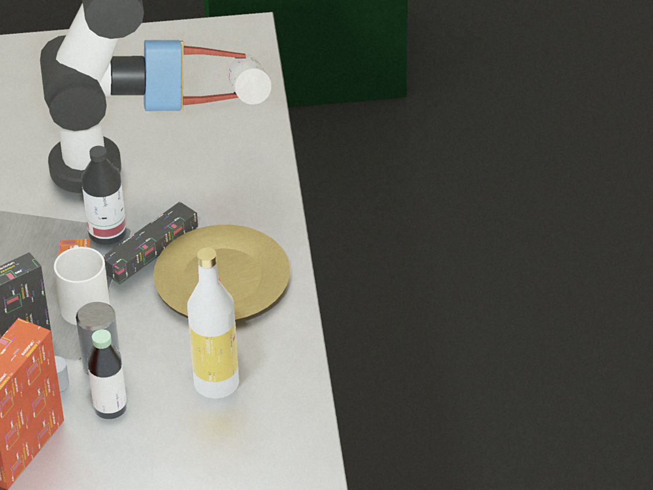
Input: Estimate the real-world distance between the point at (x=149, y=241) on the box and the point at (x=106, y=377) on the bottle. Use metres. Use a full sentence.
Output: The direct distance between the point at (x=149, y=241) on the box and the point at (x=106, y=377) on the bottle works out to 0.39 meters.
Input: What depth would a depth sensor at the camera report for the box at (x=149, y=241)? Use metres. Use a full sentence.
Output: Relative to the camera, the box at (x=149, y=241) sits at a depth of 3.88 meters.
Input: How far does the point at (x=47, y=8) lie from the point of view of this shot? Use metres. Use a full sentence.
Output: Relative to the camera, the point at (x=47, y=8) sits at a depth of 5.83 meters.
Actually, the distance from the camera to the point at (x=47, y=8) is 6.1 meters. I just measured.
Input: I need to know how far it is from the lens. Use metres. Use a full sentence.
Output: Measured from the camera, the point at (x=47, y=8) is 6.1 meters away.
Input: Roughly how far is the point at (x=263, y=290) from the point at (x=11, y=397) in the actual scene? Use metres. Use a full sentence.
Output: The Euclidean distance from the point at (x=263, y=290) to the point at (x=11, y=397) measures 0.6 meters.
